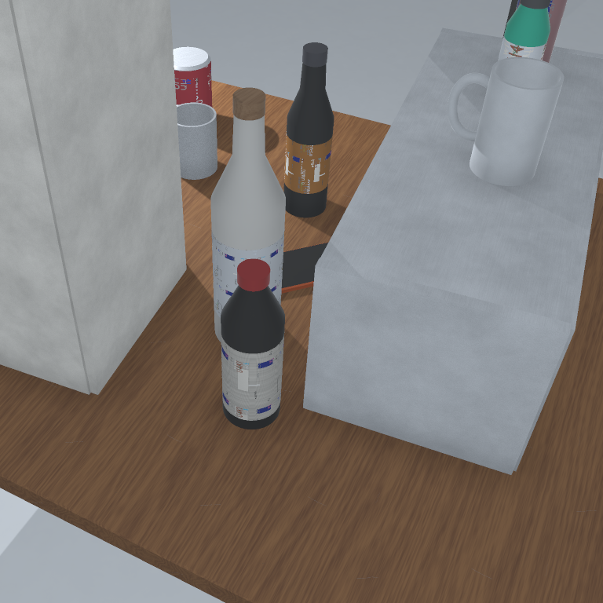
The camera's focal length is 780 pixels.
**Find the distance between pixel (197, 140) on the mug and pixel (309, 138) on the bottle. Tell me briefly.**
Around 18.4 centimetres, point to point.

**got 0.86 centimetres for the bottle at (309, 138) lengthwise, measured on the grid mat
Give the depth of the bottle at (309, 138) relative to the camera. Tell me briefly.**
I'd say 98.8 centimetres.

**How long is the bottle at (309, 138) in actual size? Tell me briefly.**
It looks closer to 23.5 centimetres, so I'd double-check that 0.86 centimetres.

